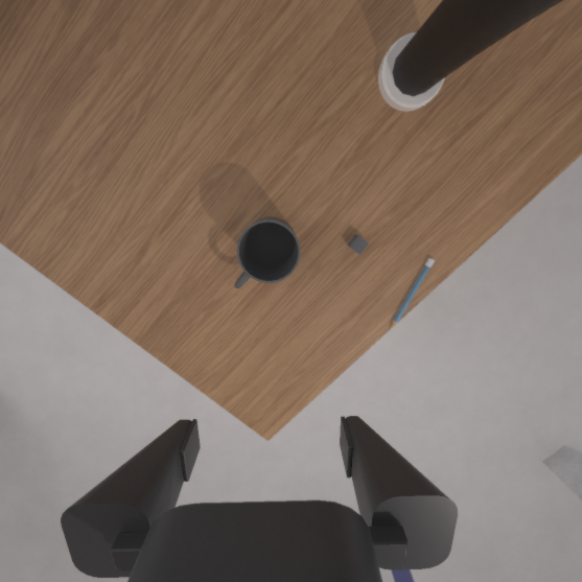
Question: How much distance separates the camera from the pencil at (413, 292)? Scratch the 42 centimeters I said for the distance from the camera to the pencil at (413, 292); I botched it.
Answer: About 52 centimeters.

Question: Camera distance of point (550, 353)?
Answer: About 152.4 centimeters.

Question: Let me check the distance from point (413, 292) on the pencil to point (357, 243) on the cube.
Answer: About 13.3 centimeters.

